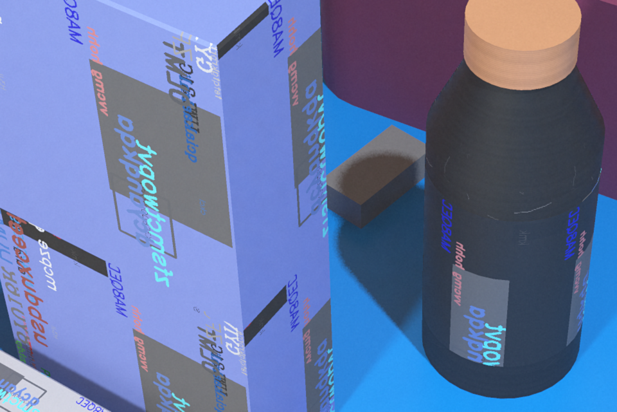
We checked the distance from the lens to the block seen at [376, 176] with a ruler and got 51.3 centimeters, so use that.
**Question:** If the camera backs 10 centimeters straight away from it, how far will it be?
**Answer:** 61.3 centimeters

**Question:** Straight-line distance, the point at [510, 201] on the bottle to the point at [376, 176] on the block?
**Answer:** approximately 10.7 centimeters

